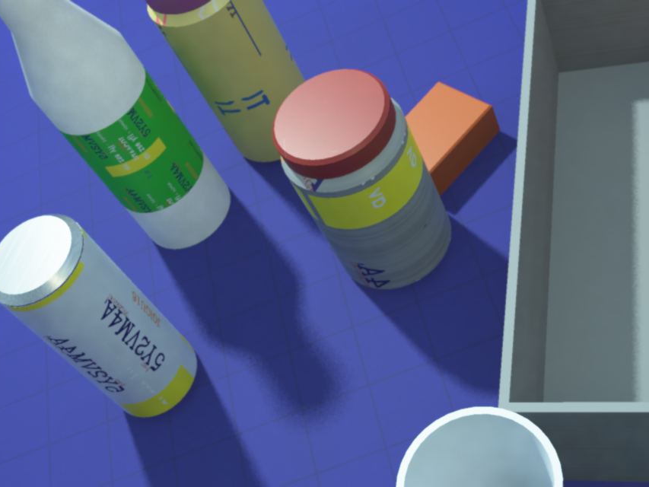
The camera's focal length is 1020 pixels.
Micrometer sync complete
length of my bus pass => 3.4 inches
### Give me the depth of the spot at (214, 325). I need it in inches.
Maybe 23.7 inches.

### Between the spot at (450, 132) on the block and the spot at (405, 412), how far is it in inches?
About 6.6 inches, straight-line.

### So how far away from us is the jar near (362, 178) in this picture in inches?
Approximately 19.3 inches.

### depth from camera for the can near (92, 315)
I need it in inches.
Its depth is about 19.7 inches.

